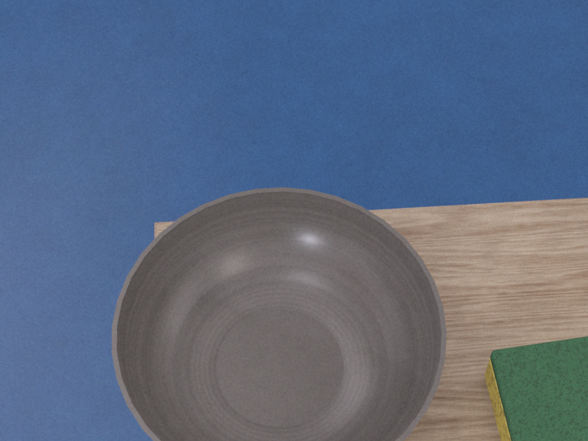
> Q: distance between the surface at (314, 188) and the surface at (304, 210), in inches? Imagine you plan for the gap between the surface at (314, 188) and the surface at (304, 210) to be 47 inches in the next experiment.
36.2
